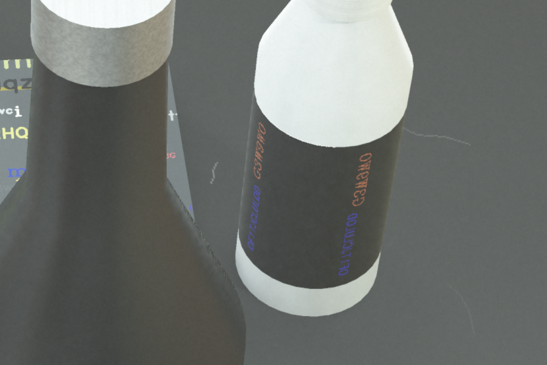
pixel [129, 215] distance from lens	52 centimetres
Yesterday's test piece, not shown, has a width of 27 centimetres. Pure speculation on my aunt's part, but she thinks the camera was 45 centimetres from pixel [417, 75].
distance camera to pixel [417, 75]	91 centimetres
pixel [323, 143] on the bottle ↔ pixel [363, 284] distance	8 centimetres
